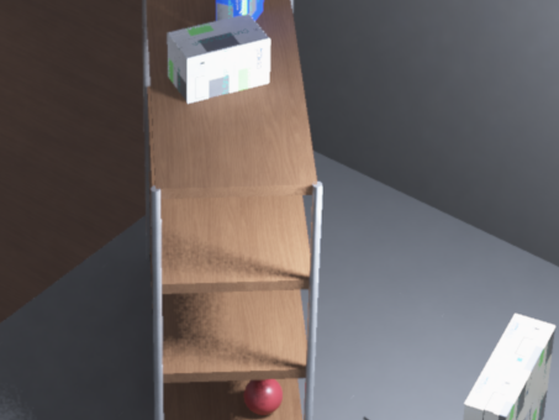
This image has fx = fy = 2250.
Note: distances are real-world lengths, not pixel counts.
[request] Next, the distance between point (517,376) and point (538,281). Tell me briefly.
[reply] Around 0.61 meters.
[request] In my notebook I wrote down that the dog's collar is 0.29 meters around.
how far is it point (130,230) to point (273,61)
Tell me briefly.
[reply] I'd say 0.6 meters.
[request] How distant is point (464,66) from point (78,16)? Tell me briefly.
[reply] Looks like 2.42 meters.
